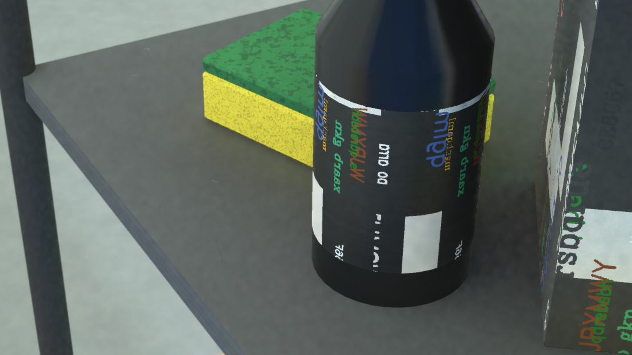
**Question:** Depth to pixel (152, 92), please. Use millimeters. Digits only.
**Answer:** 524

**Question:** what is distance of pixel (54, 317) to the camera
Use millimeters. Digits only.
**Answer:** 613

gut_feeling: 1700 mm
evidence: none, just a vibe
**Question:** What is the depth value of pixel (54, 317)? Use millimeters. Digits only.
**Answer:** 613

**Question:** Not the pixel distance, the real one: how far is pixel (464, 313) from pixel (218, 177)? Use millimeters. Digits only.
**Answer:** 122

